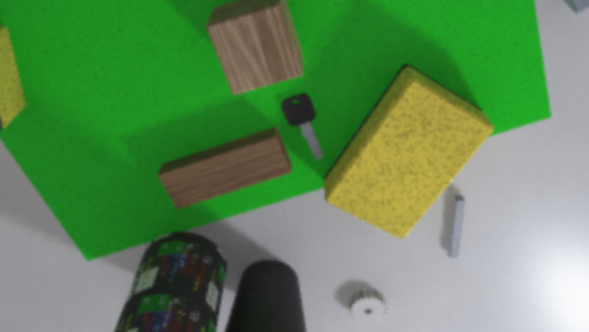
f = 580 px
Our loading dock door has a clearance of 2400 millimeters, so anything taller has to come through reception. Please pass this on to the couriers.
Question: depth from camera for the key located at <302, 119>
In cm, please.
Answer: 40 centimetres

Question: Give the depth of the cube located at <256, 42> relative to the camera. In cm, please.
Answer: 33.3 centimetres

